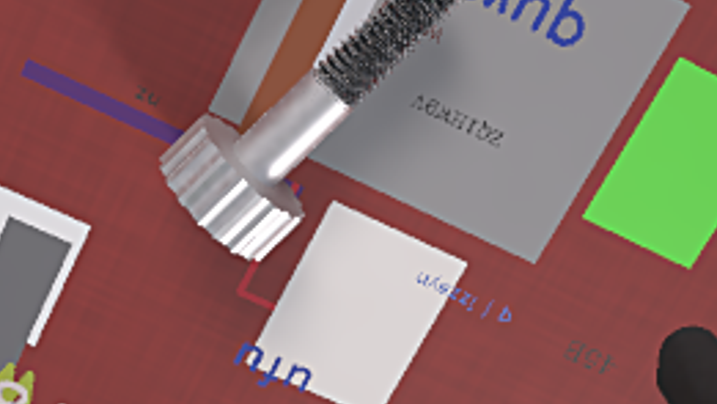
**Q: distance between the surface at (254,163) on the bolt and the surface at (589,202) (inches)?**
roughly 4 inches

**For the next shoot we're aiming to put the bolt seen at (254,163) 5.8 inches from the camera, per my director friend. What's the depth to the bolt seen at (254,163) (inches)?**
roughly 10.4 inches

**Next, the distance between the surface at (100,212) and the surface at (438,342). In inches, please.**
roughly 4.3 inches

